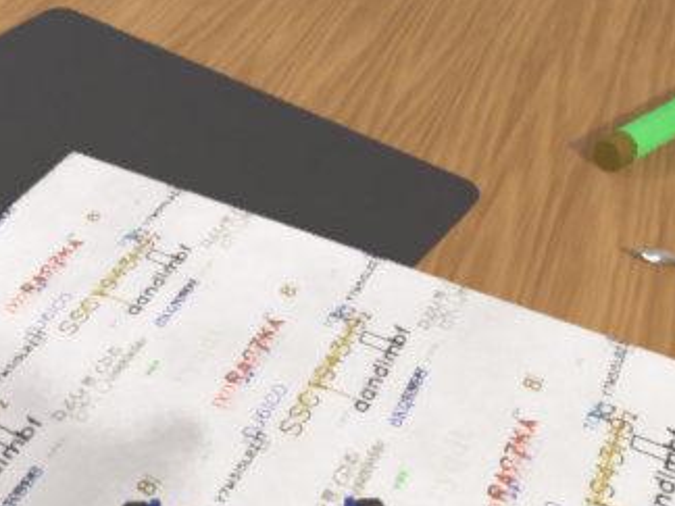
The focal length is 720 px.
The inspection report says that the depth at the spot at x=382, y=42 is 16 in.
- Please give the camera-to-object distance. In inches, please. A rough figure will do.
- Depth: 16 in.
